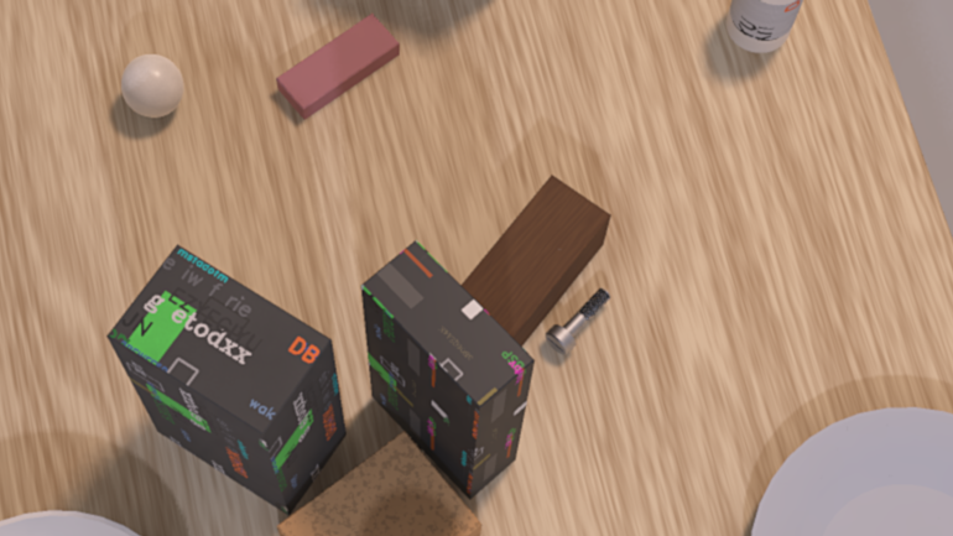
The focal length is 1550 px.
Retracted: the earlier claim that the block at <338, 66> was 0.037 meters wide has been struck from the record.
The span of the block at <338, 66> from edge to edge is 0.033 meters.
